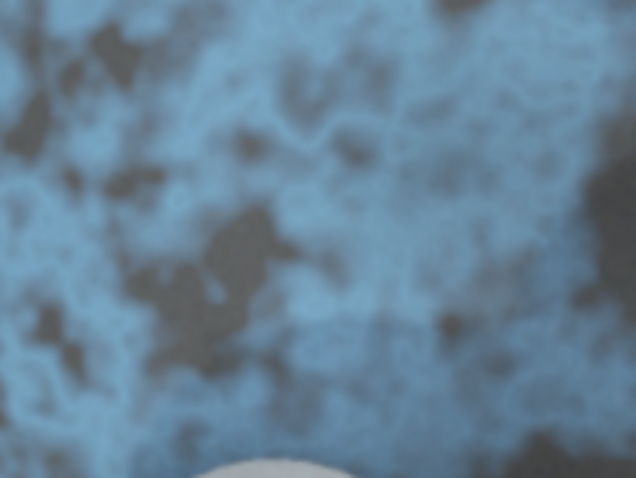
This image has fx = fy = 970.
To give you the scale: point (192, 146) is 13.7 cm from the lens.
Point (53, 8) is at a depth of 13.9 cm.
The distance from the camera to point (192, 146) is 13.7 cm.
